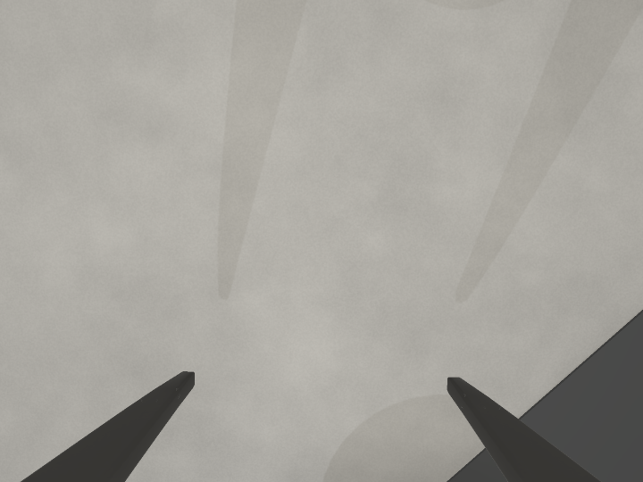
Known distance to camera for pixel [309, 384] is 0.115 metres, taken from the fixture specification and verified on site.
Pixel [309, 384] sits 0.115 metres from the camera.
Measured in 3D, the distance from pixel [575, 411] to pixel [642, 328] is 0.032 metres.
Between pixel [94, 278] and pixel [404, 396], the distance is 0.1 metres.
